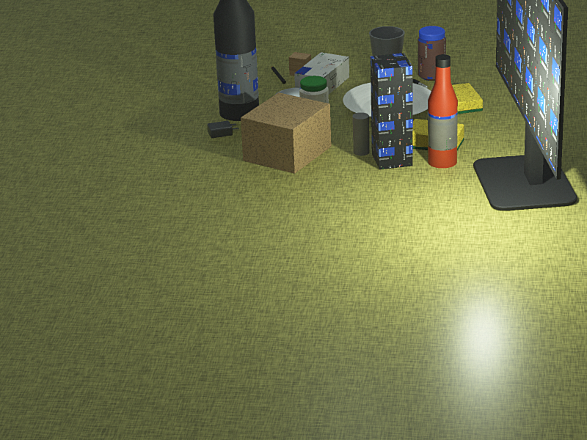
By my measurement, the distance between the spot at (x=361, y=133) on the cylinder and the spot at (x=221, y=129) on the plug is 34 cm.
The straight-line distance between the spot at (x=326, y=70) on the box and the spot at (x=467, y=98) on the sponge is 36 cm.
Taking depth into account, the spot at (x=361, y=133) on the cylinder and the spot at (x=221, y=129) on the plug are 34 cm apart.
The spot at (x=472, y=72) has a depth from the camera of 407 cm.
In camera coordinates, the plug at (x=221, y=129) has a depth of 379 cm.
